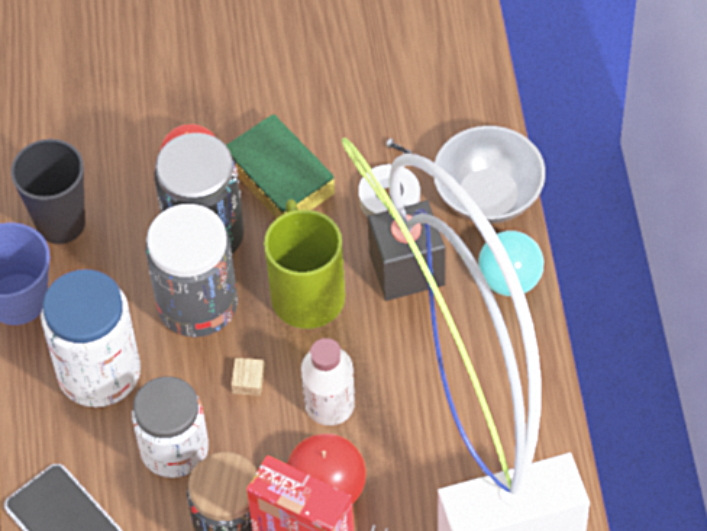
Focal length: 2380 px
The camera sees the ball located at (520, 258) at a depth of 8 ft.
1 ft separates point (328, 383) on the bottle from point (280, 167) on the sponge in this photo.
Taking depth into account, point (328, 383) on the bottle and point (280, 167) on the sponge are 1 ft apart.
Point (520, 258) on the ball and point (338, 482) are 1.1 ft apart.
